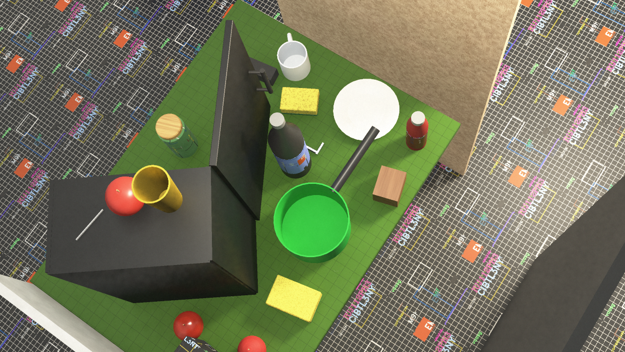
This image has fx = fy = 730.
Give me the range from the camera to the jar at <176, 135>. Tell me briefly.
Maybe 1.67m.
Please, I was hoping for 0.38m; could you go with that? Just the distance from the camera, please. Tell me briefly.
Somewhere near 1.67m.
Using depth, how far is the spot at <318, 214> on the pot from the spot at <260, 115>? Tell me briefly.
approx 0.27m
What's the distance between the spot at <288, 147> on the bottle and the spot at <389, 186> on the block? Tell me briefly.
Close to 0.26m.
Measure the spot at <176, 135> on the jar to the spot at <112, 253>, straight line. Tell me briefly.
Around 0.44m.
